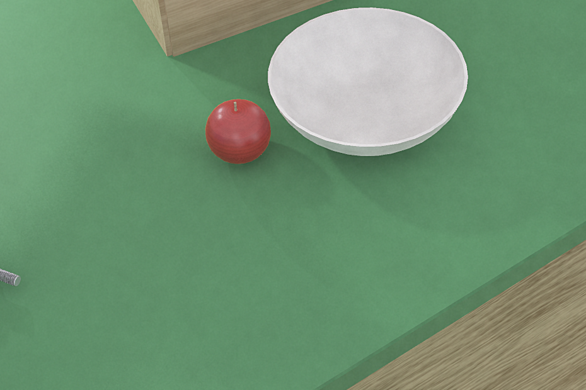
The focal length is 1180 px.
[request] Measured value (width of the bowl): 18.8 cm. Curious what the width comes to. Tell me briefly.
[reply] The physical width of the bowl comes out to 18.8 cm.
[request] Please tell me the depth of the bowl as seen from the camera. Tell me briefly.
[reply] In camera coordinates, the bowl has a depth of 118.2 cm.
